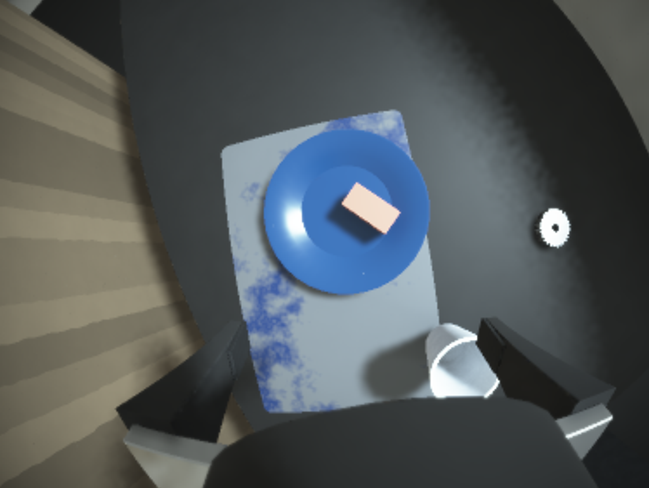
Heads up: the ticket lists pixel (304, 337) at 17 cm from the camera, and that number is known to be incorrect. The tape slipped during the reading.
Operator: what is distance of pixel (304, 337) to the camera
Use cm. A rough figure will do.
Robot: The camera sees pixel (304, 337) at a depth of 34 cm.
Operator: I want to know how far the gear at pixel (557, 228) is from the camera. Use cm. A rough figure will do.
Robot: Relative to the camera, the gear at pixel (557, 228) sits at a depth of 28 cm.
